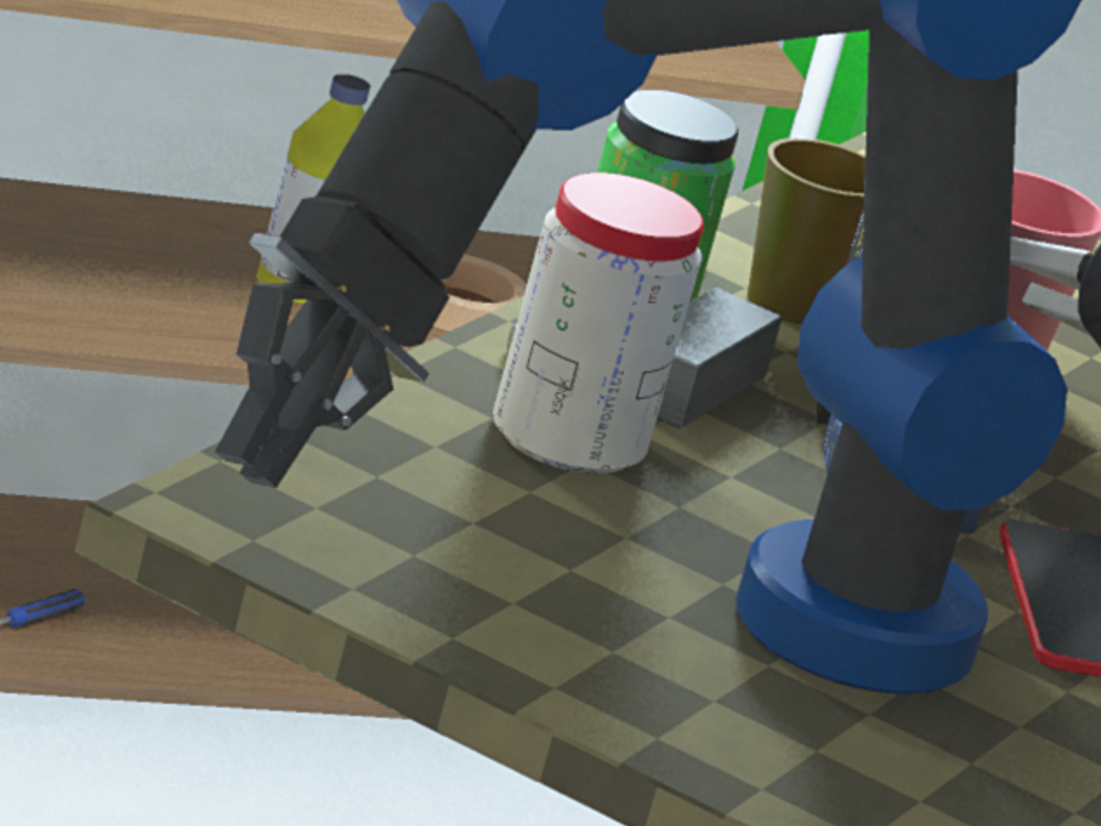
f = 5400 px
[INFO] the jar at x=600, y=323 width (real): 0.08m
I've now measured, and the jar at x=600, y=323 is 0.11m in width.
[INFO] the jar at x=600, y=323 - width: 0.11m
